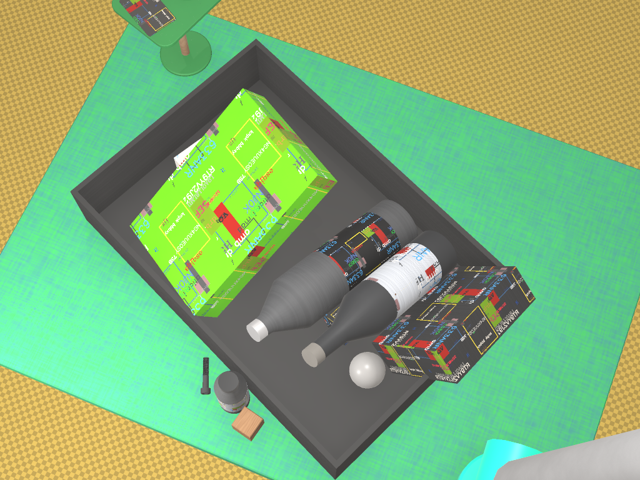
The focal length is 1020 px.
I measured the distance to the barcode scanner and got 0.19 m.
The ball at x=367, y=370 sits 1.58 m from the camera.
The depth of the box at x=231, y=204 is 1.53 m.
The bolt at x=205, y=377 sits 1.62 m from the camera.
